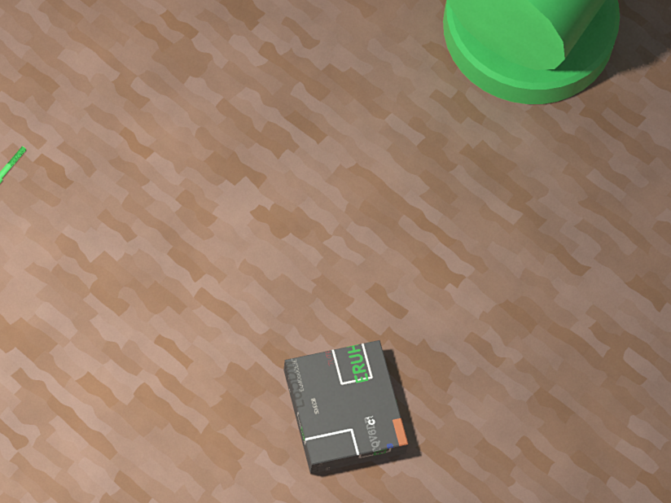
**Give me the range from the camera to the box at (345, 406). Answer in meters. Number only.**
2.21

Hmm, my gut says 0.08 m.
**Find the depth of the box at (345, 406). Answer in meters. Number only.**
2.21

